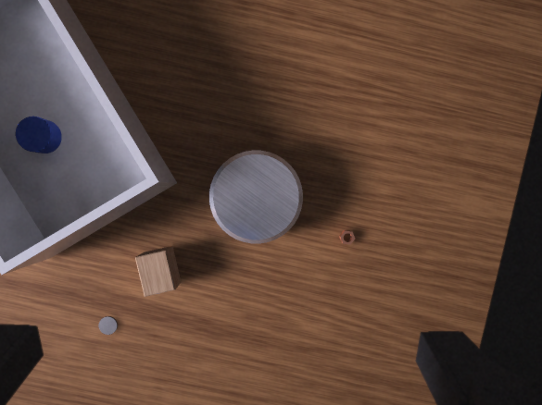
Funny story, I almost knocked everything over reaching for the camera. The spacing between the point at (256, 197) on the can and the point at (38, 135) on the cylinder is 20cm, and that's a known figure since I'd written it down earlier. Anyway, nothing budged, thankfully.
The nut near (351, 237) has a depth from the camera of 38cm.
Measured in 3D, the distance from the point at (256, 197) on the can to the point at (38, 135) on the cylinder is 20cm.
